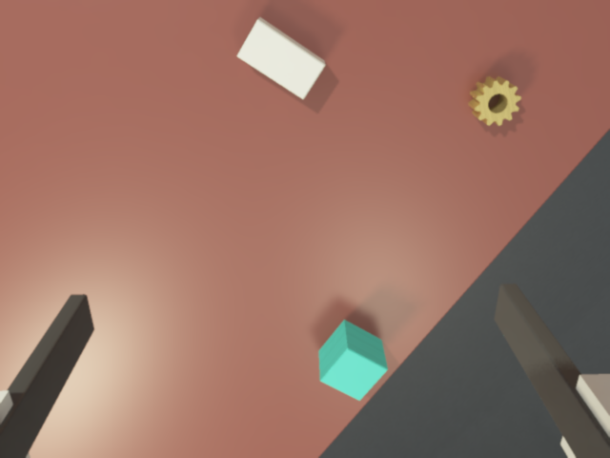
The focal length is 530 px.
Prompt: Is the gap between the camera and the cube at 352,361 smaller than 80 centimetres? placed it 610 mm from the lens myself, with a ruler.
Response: Yes.

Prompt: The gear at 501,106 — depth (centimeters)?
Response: 52.6 centimetres.

